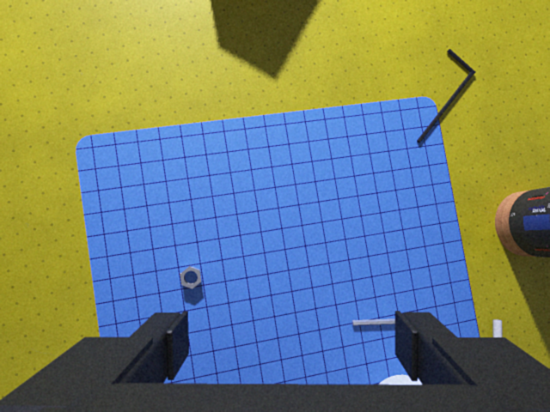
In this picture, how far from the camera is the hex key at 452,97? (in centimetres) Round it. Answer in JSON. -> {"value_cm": 31}
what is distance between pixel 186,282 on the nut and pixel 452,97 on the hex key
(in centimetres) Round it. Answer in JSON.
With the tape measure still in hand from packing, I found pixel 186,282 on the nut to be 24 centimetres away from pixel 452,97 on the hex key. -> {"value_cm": 24}
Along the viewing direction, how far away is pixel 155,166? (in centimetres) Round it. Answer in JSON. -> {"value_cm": 28}
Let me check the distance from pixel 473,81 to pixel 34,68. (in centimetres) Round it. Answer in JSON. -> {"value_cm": 32}
